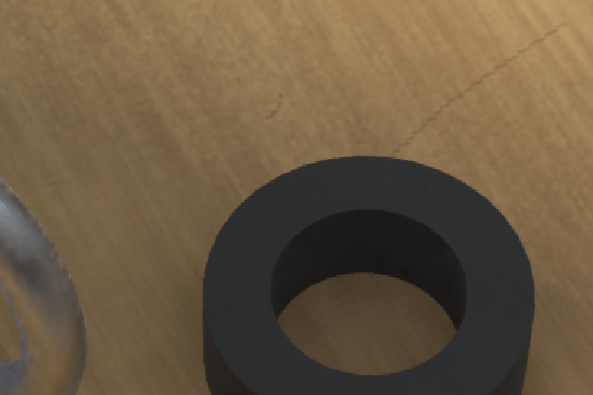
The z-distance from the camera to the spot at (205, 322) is 54.8 centimeters.
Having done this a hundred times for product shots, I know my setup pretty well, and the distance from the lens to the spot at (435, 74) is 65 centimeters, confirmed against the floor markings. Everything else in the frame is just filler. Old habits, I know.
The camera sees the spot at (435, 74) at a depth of 65 centimeters.
